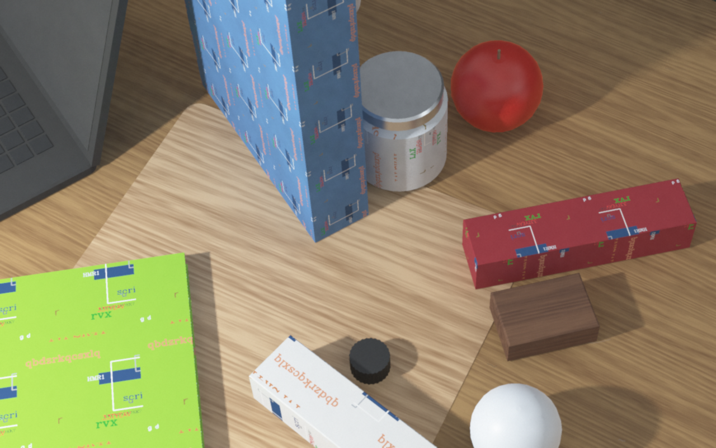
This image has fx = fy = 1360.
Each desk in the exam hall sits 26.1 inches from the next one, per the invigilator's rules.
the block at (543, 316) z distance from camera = 41.6 inches
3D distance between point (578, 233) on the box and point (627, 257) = 2.2 inches
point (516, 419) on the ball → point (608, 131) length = 13 inches
